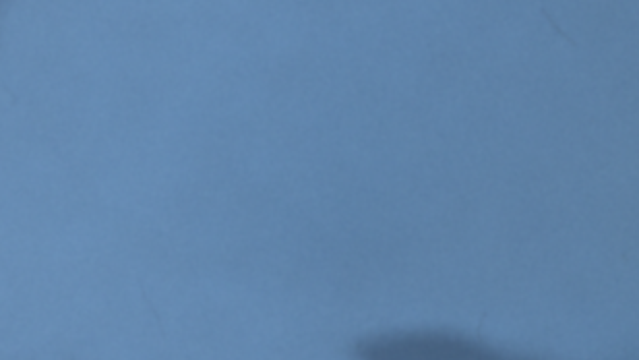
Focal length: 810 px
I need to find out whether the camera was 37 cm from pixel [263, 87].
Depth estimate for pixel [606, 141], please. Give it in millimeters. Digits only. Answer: 139
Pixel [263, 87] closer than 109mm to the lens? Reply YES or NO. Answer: NO.
